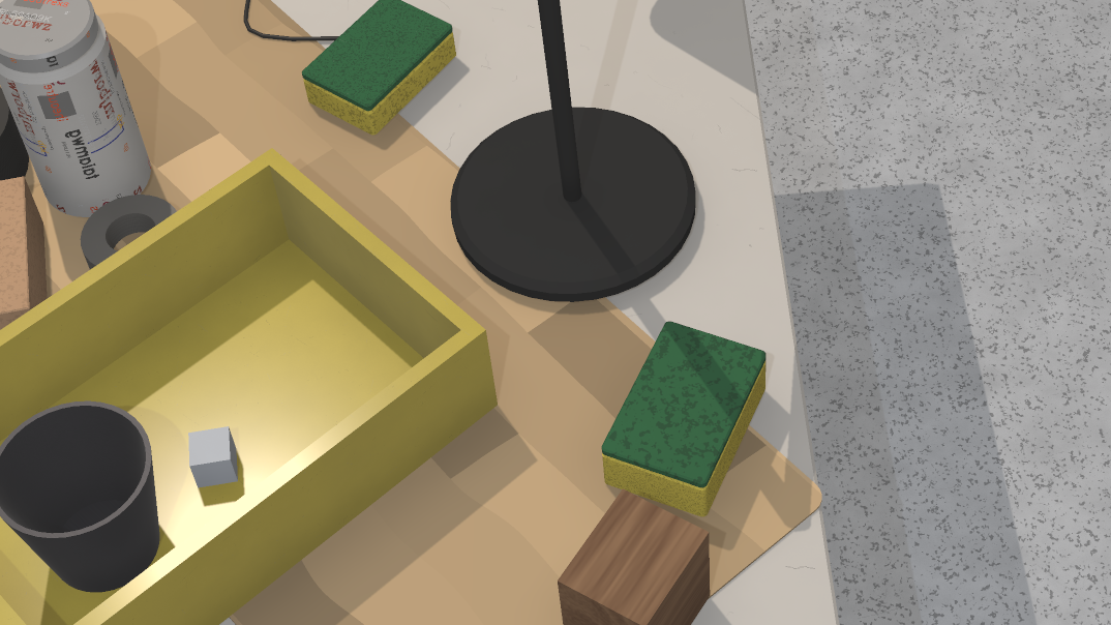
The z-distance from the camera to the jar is 121.2 cm.
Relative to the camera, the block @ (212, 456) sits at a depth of 114.6 cm.
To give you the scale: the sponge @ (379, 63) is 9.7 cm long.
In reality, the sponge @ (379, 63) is 6.6 cm wide.
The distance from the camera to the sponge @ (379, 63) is 133.9 cm.
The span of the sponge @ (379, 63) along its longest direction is 9.7 cm.
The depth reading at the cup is 114 cm.
